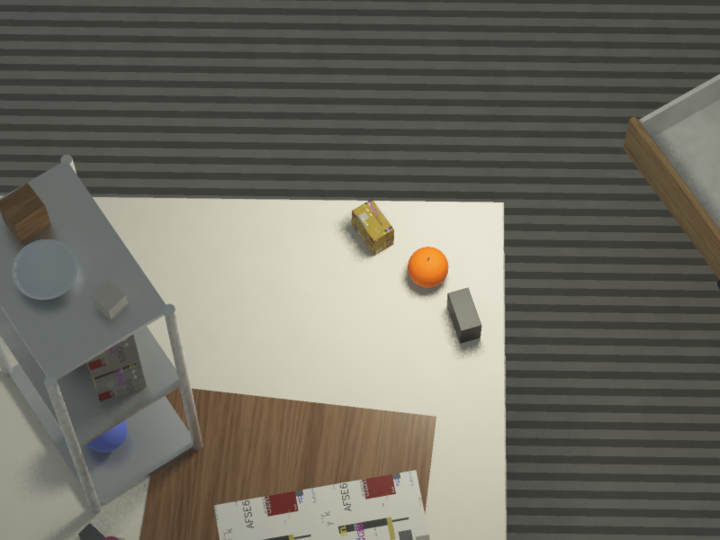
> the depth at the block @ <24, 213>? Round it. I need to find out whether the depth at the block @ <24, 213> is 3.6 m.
~2.9 m
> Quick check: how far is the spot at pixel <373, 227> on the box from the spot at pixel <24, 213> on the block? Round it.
~0.7 m
